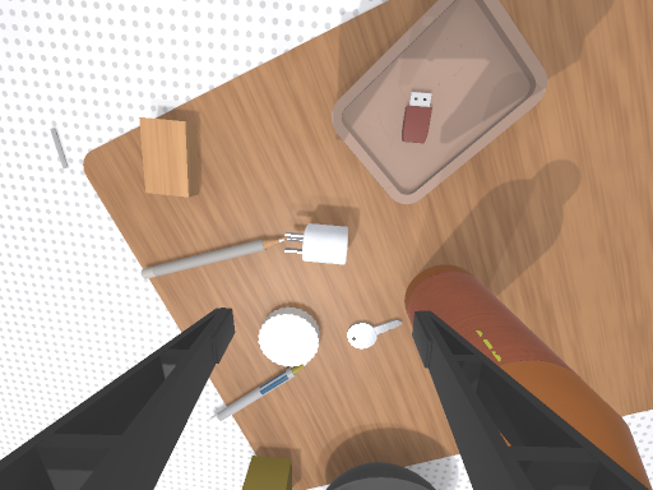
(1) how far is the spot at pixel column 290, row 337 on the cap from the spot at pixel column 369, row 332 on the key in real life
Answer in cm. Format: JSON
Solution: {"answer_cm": 7.2}
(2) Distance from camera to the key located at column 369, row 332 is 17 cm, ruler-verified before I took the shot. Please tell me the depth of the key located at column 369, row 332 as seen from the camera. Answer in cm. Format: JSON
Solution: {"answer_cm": 17}
